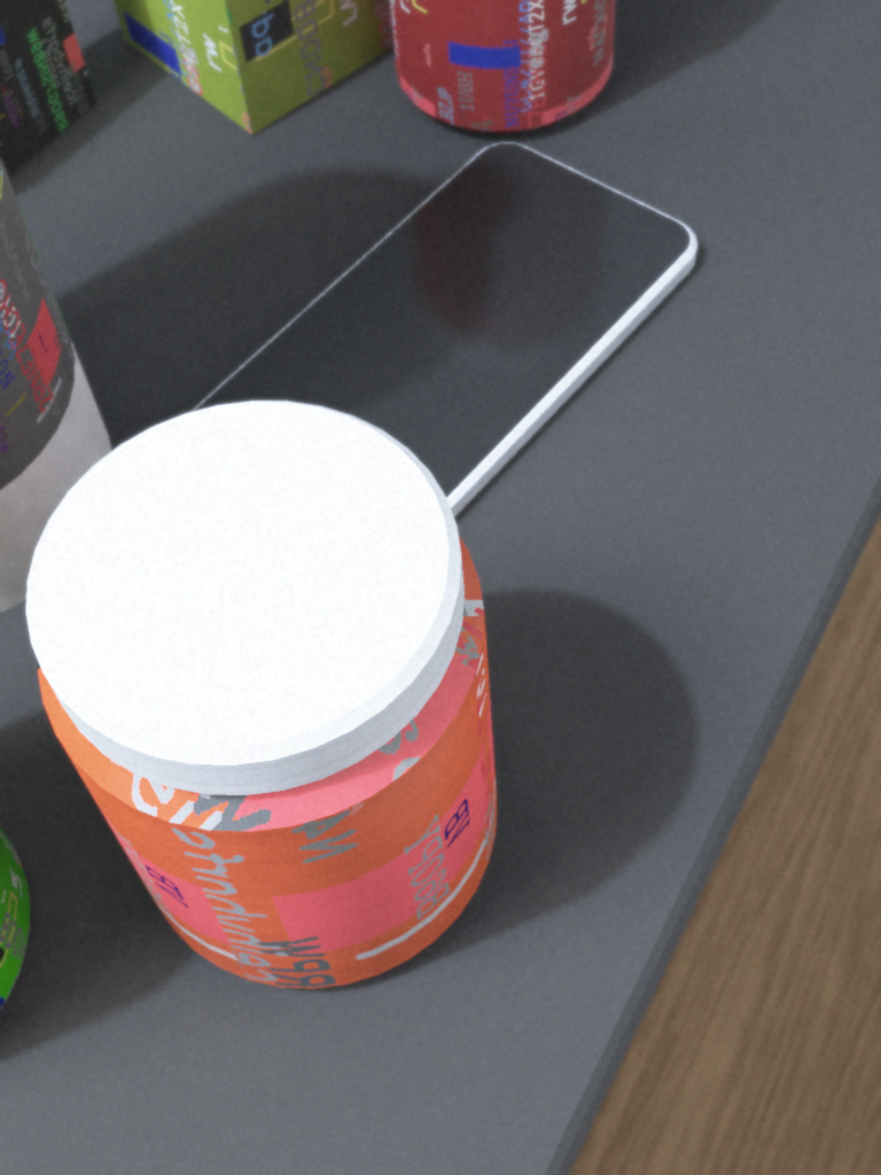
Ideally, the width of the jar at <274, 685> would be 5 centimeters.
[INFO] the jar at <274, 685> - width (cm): 7
